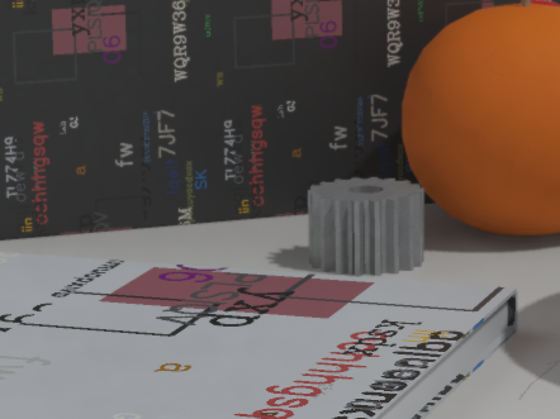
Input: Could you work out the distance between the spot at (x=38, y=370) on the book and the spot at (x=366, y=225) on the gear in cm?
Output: Somewhere around 15.5 centimetres.
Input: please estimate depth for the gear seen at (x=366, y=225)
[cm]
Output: Somewhere near 80.1 centimetres.
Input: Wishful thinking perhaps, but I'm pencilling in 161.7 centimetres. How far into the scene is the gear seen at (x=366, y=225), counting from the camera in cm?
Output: Around 80.1 centimetres.
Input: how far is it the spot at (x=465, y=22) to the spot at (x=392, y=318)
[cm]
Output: roughly 14.9 centimetres
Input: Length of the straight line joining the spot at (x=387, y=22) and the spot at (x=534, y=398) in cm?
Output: The distance is about 21.6 centimetres.
